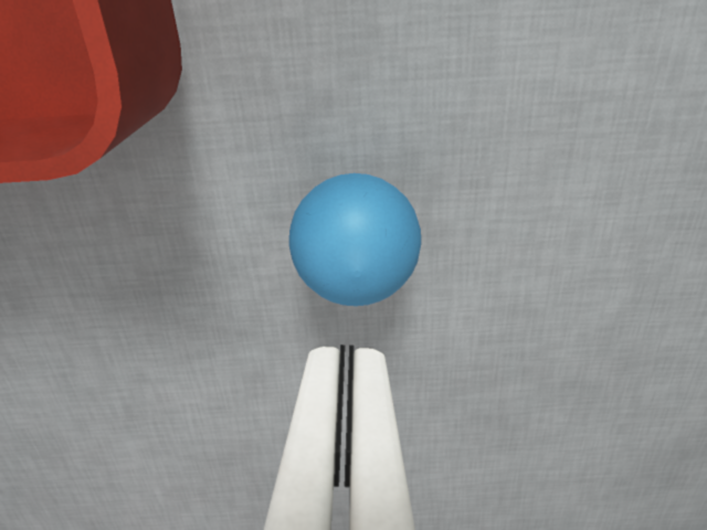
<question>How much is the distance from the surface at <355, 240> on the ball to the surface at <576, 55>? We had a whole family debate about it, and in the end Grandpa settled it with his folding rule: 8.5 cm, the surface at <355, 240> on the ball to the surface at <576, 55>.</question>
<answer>I get 8.5 cm.</answer>
